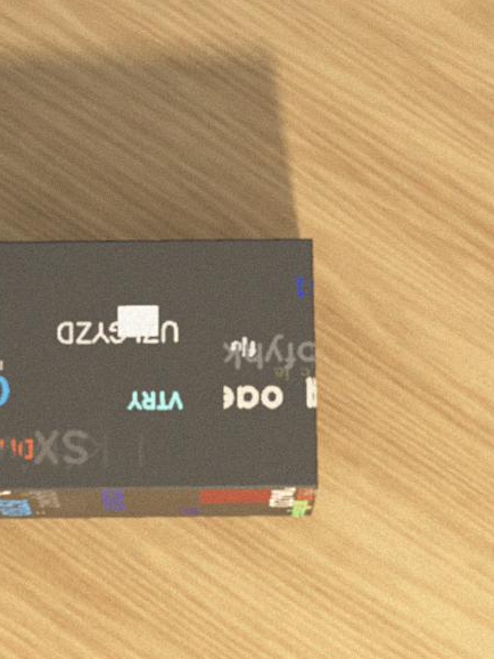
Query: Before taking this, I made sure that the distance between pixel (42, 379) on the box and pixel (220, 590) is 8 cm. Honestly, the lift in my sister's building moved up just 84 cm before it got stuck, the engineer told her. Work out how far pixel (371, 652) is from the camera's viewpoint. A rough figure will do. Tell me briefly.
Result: 68 cm from the camera.
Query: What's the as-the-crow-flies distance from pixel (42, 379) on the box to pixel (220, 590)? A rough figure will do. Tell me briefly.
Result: Using the given value, 8 cm.
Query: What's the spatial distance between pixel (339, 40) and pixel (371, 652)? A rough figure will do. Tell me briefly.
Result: 18 cm
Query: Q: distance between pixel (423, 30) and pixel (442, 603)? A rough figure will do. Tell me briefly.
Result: 17 cm
